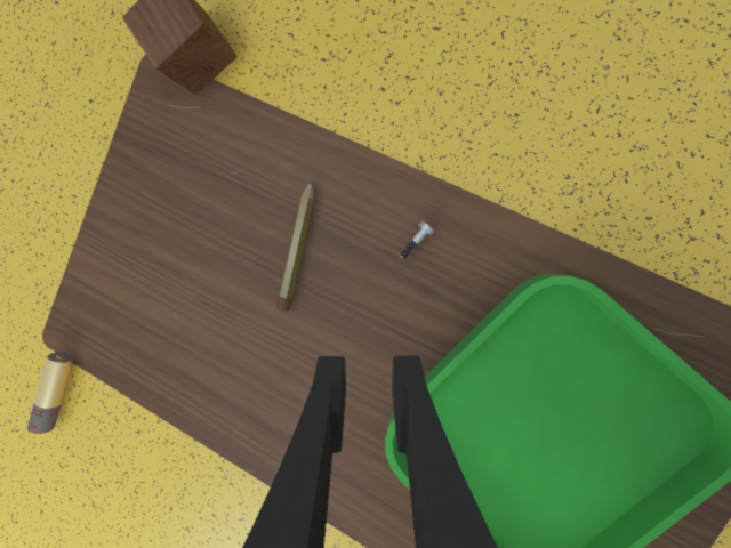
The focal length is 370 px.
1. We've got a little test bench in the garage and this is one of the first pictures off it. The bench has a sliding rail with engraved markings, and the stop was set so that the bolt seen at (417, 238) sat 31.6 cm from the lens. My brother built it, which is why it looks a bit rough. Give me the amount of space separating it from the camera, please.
31.6 cm
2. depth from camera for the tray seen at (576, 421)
~30.5 cm
